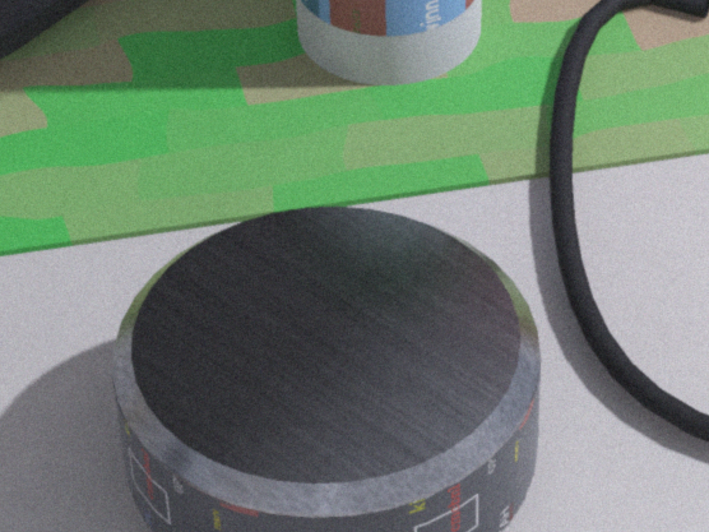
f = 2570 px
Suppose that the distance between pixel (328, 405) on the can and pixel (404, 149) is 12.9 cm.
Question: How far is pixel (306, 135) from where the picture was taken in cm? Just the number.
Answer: 65.8

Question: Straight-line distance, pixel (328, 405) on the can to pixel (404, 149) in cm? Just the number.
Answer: 12.9

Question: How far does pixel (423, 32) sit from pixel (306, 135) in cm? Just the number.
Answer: 4

